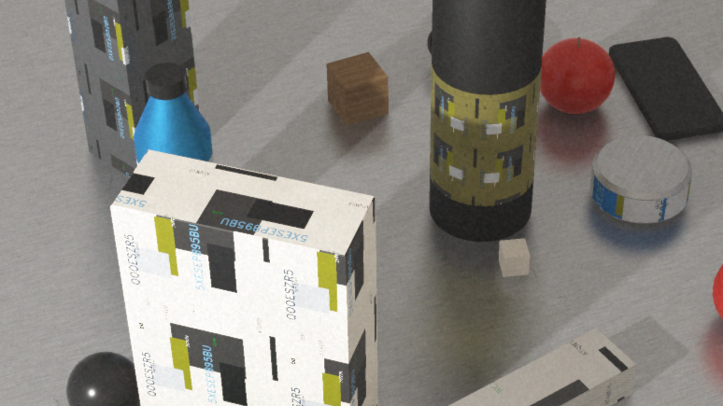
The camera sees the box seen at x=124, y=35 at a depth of 1.35 meters.
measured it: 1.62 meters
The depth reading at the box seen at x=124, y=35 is 1.62 meters.
